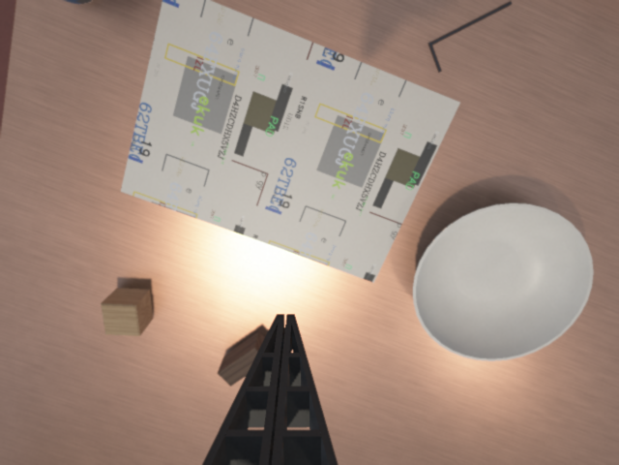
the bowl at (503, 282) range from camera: 46.3 cm
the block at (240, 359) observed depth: 47.7 cm
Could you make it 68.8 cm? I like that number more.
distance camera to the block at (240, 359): 47.7 cm
